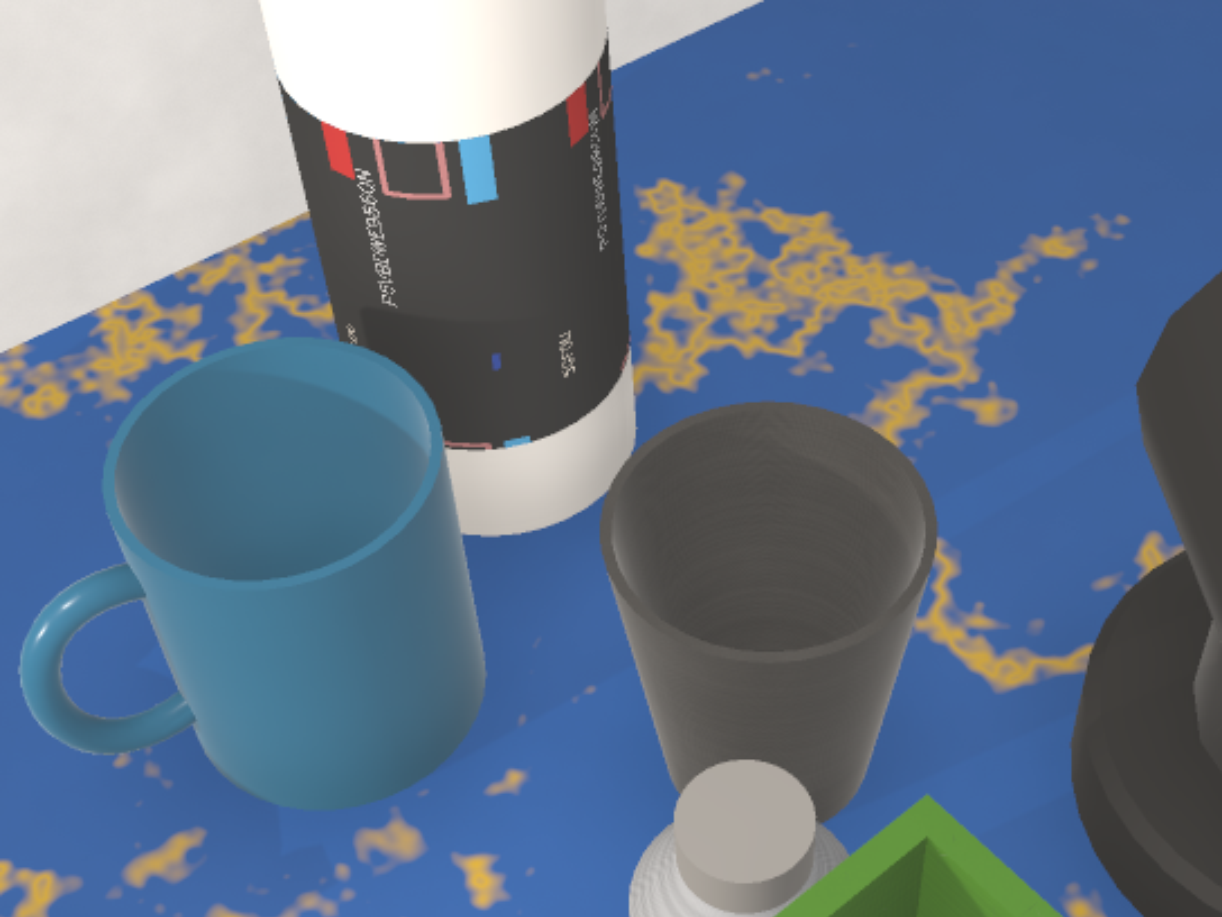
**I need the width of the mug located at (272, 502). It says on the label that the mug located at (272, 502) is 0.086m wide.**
0.086m

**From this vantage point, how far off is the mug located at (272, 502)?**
Around 0.459m

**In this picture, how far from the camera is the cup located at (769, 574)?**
Around 0.443m

